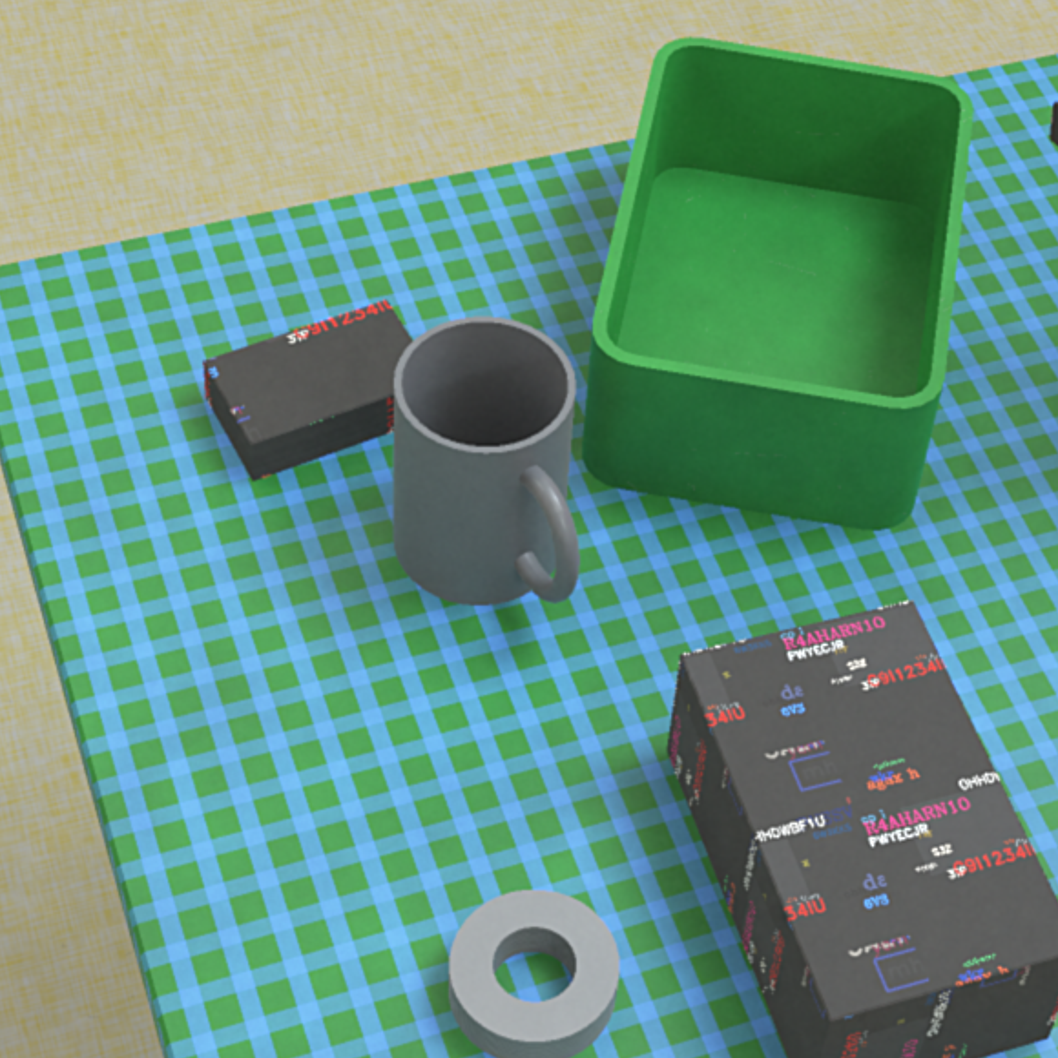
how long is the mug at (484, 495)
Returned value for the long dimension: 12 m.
It looks closer to 12.4 cm, so I'd double-check that 12 m.
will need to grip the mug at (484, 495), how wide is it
7.1 cm
